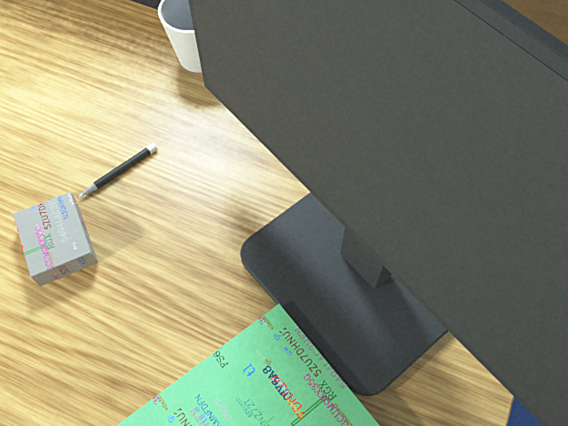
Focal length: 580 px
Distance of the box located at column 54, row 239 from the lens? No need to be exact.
64 cm.
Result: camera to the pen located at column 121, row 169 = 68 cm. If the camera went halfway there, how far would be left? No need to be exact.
34 cm.
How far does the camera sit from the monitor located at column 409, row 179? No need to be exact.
40 cm.
